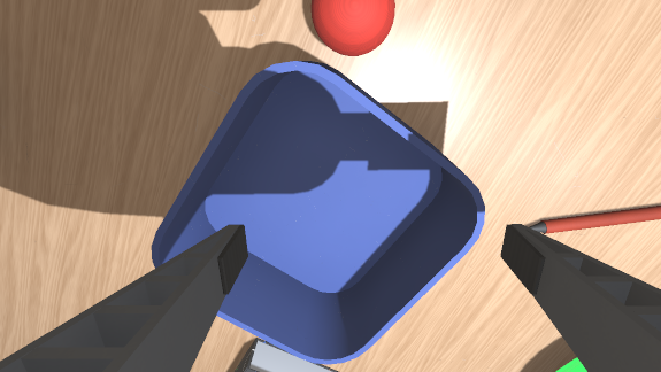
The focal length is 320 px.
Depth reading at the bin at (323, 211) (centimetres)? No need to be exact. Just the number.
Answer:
23
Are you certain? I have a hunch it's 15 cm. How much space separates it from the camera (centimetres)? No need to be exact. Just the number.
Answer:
23
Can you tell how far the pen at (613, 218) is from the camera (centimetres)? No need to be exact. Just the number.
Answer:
22
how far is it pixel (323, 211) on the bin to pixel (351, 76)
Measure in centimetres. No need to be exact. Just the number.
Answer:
9
